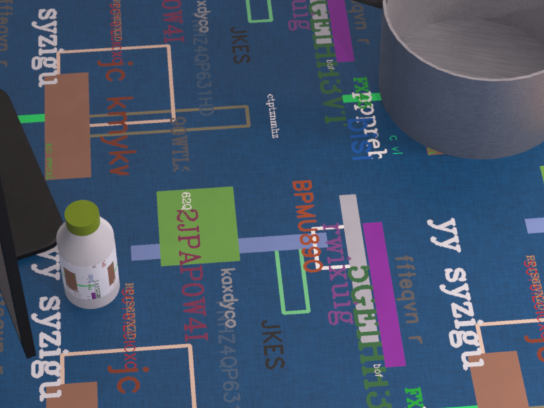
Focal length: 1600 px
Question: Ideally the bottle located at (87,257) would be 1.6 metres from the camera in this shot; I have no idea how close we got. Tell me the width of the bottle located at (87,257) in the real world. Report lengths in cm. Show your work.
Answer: Distance ≈ 141.2 cm
Endpoints: (60, 258), (115, 250)
Size in pixels = √((115 − 60)² + (258 − 250)²) = 56 px
Physical size = distance × size in pixels / focal length = 141.2 × 56 / 1600 = 4.9 cm
